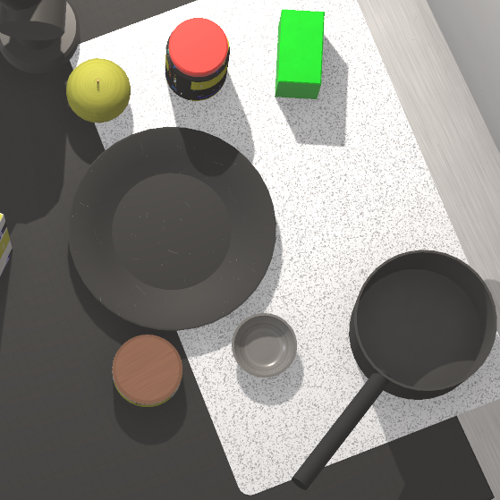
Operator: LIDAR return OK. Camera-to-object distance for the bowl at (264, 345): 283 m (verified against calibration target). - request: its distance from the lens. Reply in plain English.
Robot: That 283 m doesn't fit this picture. I'd estimate 283 cm.
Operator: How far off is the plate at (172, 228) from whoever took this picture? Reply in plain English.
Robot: It's roughly 286 cm from the lens.
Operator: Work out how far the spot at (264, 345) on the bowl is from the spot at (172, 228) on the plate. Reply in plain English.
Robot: The distance is about 18 cm.
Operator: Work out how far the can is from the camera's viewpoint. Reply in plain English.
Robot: Maybe 280 cm.
